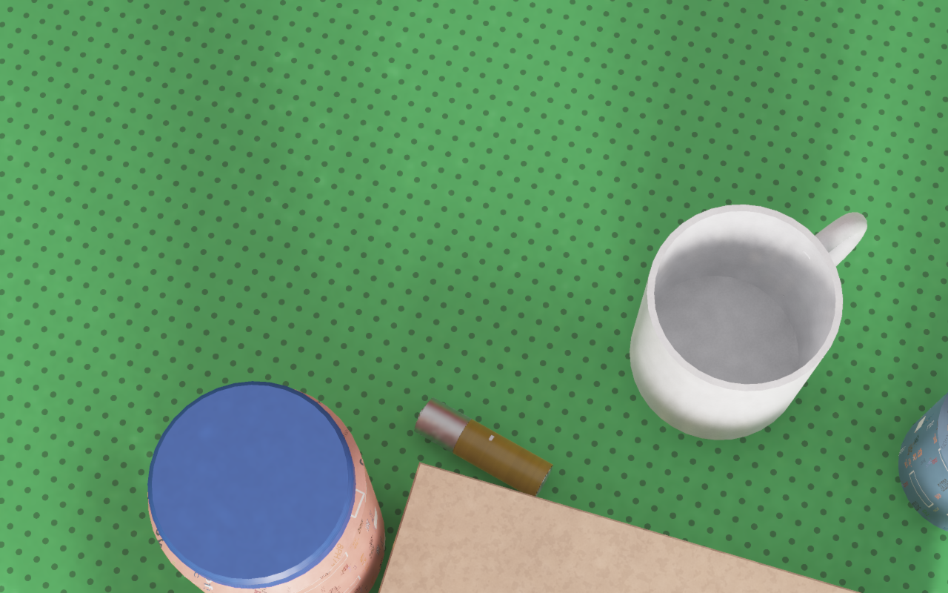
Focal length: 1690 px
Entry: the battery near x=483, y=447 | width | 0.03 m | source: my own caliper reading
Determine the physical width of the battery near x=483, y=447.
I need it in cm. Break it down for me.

Real size = 3.0 cm, as given
Answer: 3.0 cm
